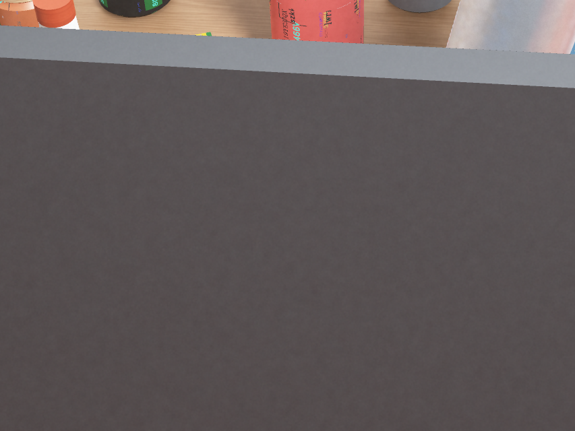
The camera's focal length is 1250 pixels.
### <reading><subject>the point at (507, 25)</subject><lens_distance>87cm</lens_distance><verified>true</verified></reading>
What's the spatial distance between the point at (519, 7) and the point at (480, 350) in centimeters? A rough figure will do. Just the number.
30

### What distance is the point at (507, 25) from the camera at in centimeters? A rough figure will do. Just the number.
87

